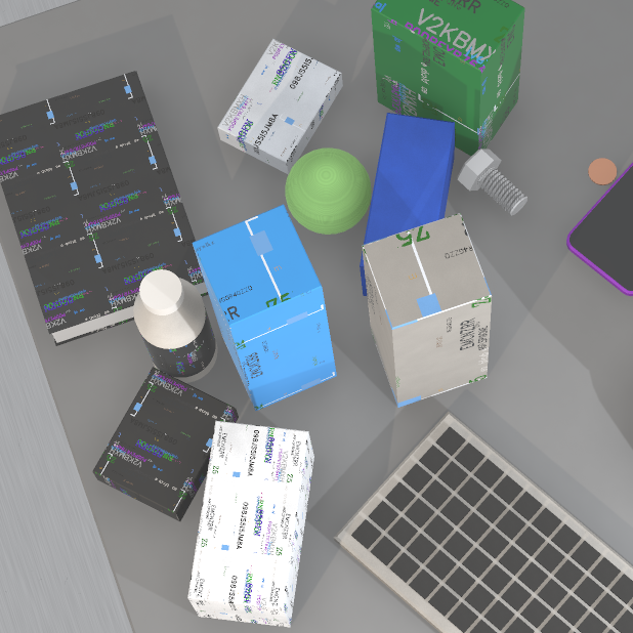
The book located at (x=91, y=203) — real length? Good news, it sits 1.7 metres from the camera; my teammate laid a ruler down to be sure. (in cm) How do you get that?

Distance from the camera ≈ 170.0 cm (as stated)
Endpoints: (59, 95), (132, 319)
Apparent span = √((132 − 59)² + (319 − 95)²) = 236 px
Focal length ≈ 2170 px
Actual span = distance from the camera × apparent span / focal length = 170.0 × 236 / 2170 = 18.5 cm
